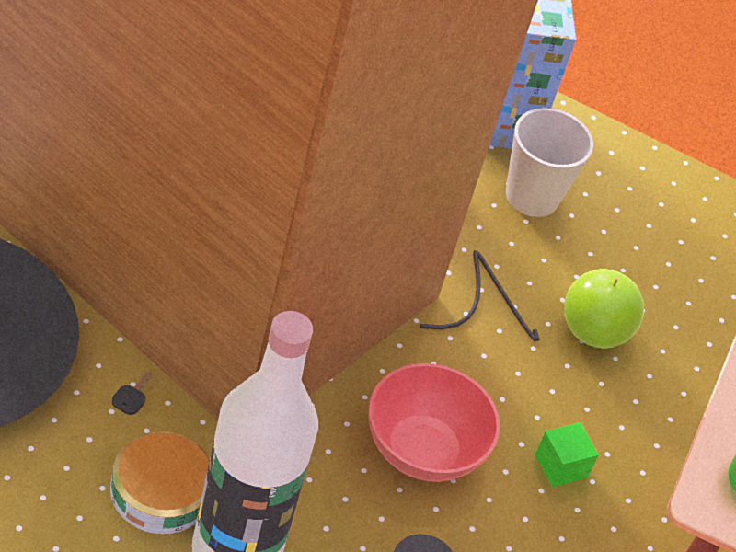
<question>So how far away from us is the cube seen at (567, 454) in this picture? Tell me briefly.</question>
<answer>Looks like 1.7 m.</answer>
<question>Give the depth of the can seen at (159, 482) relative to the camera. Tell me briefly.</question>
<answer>Maybe 1.61 m.</answer>
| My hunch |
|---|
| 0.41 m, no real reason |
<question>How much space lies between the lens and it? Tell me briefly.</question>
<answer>The depth is 1.61 m.</answer>
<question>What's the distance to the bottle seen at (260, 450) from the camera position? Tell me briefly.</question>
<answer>1.46 m, roughly.</answer>
